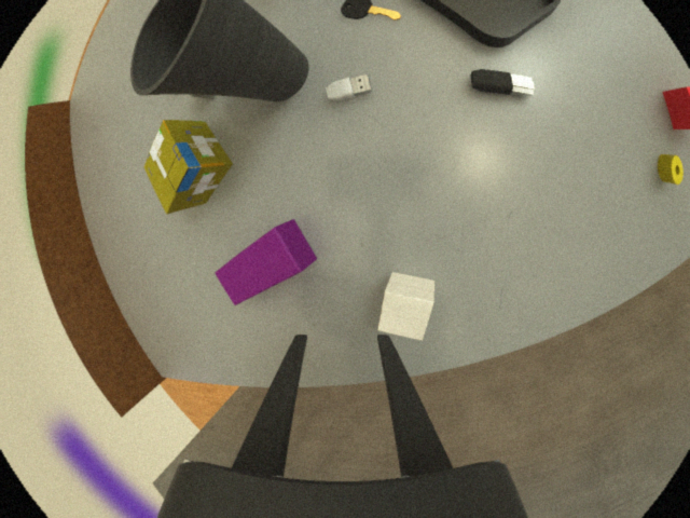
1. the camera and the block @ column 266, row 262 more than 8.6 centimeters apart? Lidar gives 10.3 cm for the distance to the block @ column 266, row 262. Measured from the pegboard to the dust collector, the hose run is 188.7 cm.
Yes.
